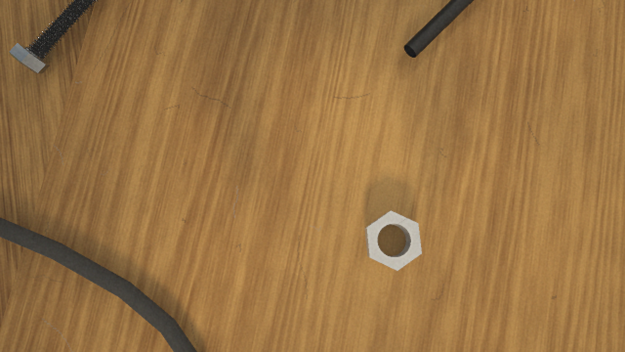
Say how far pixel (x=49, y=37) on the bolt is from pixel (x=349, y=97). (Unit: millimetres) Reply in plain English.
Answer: In the real scene, pixel (x=49, y=37) on the bolt and pixel (x=349, y=97) are separated by 129 mm, point to point.
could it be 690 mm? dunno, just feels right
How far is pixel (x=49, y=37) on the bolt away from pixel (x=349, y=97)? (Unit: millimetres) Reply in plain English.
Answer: Going straight from pixel (x=49, y=37) on the bolt to pixel (x=349, y=97) covers 129 mm.
